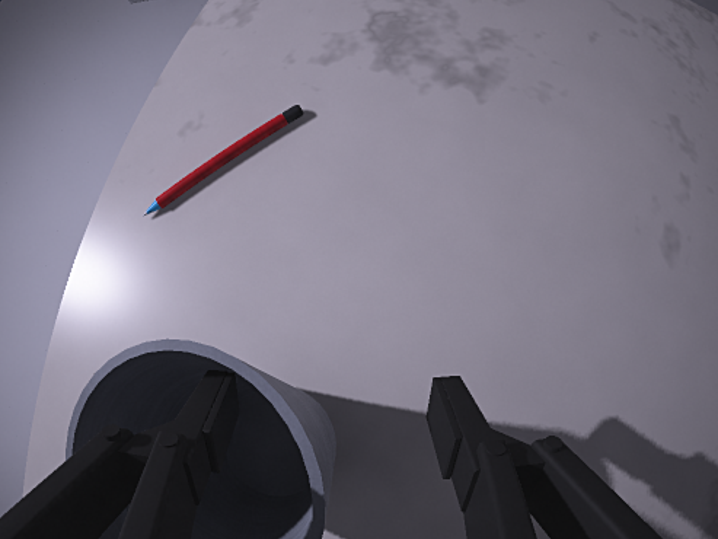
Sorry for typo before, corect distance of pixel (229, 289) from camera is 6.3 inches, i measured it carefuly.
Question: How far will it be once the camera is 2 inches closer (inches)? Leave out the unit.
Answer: 4.3

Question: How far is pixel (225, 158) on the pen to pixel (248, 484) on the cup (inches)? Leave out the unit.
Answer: 5.5

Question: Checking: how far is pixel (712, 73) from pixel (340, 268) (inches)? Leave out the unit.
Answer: 10.5

